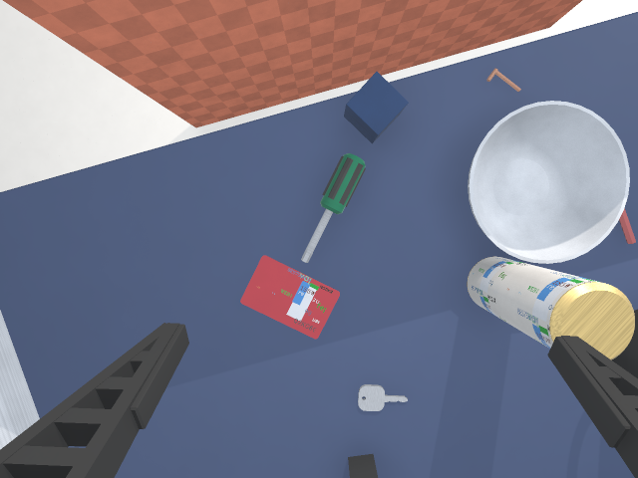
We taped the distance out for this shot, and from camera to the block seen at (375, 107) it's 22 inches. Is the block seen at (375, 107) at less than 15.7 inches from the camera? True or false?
false
